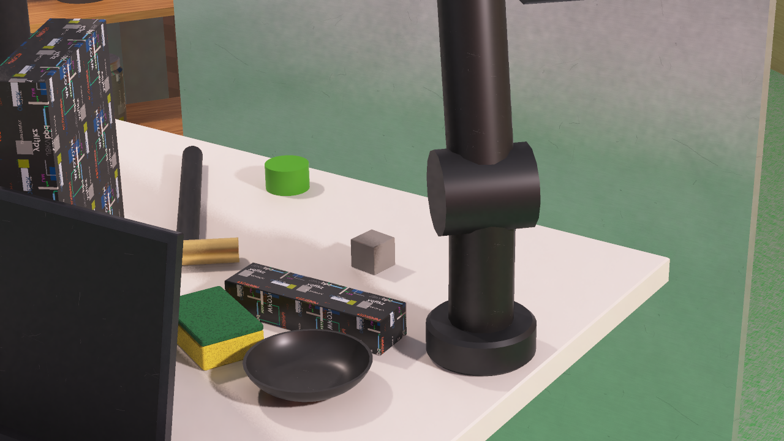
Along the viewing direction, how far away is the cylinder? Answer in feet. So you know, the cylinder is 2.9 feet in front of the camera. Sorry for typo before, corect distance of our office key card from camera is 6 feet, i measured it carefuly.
2.9 feet
